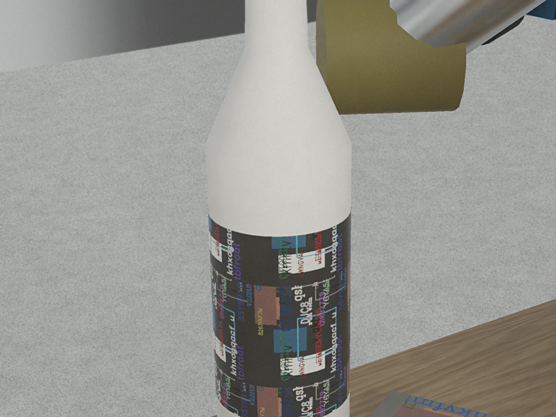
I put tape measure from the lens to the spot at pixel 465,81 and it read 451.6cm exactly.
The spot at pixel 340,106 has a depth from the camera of 74.2cm.
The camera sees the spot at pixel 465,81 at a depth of 451.6cm.
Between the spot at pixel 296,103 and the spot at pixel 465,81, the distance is 404.7cm.
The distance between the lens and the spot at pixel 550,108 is 417.5cm.
